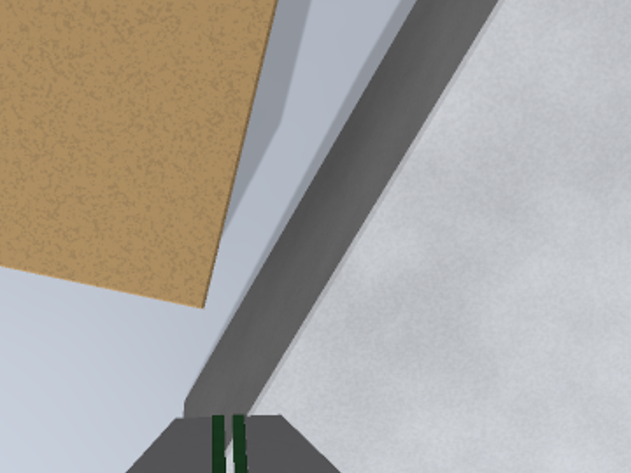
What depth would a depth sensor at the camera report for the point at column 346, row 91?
257 mm
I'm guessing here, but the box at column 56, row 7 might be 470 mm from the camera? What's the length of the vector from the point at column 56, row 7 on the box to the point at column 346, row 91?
74 mm
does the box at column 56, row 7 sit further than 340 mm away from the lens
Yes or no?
No
